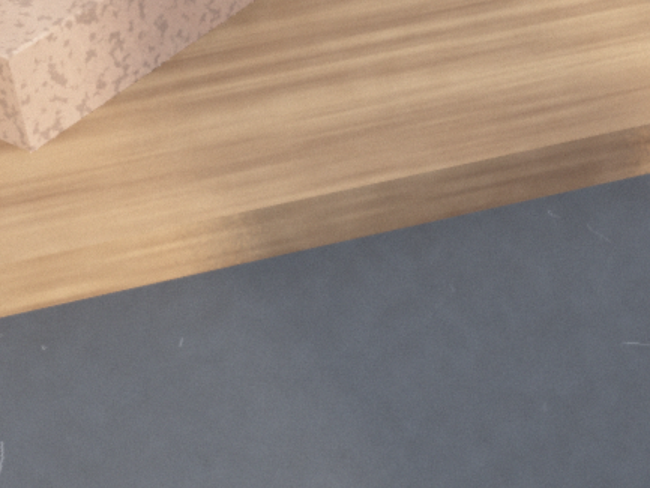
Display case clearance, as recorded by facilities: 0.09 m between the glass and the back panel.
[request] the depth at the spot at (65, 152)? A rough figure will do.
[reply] 0.4 m
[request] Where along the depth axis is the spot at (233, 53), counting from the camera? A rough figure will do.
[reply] 0.44 m
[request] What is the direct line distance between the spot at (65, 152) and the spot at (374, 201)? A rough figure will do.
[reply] 0.09 m
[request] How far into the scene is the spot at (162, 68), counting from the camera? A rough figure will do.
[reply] 0.44 m
